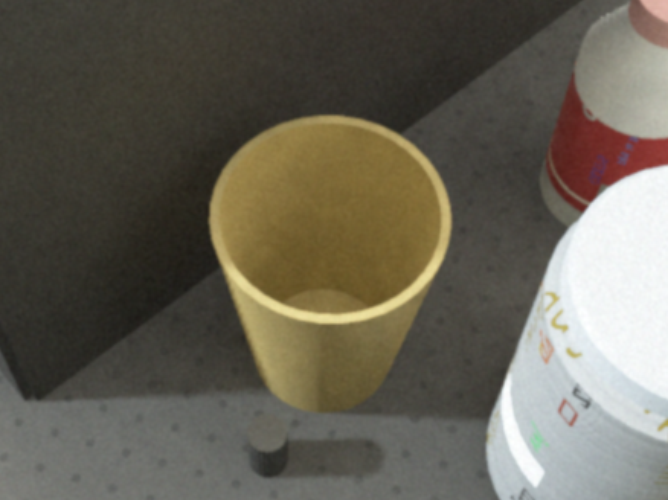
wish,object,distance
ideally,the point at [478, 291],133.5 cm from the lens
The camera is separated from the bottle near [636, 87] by 44.6 cm.
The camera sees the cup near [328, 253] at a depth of 48.6 cm.
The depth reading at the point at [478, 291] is 51.3 cm.
